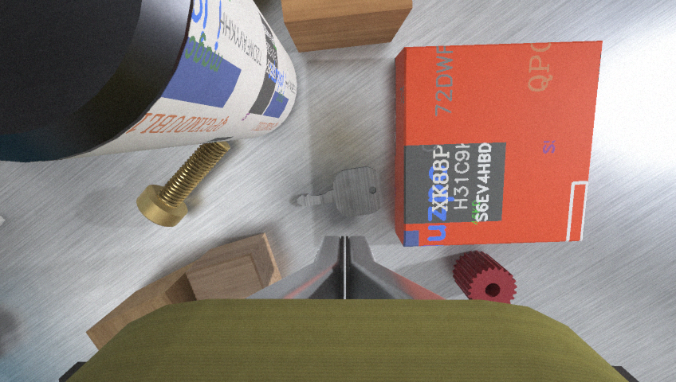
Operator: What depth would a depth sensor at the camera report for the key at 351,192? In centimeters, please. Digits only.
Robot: 18
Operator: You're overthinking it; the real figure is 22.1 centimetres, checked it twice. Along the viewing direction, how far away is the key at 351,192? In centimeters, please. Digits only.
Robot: 22.1
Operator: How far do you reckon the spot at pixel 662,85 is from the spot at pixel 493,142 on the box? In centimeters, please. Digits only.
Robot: 12.7
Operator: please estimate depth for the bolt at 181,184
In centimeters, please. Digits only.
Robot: 20.3
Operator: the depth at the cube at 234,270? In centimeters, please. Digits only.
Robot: 19.2
